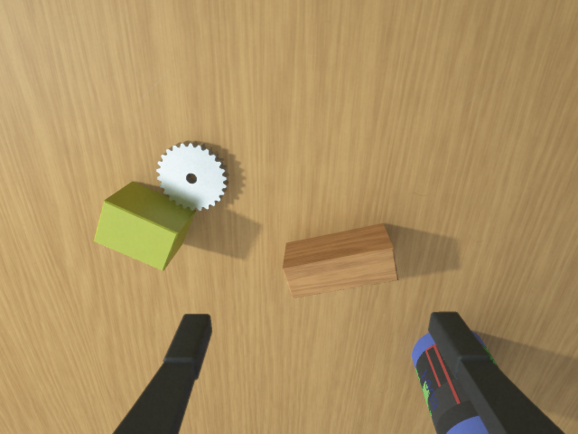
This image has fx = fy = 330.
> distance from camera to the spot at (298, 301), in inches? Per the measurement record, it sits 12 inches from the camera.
12 inches
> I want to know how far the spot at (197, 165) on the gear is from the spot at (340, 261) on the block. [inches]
4.9 inches
